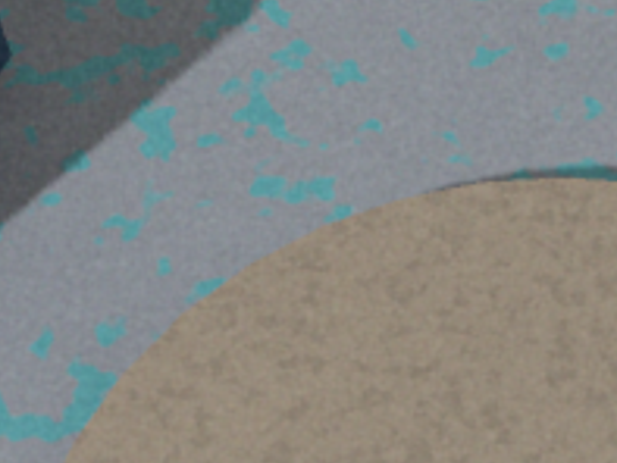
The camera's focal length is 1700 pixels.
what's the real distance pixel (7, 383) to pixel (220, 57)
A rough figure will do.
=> approximately 4 centimetres
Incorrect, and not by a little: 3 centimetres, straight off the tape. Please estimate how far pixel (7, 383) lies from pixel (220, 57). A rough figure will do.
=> 3 centimetres
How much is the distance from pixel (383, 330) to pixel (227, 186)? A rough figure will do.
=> approximately 2 centimetres
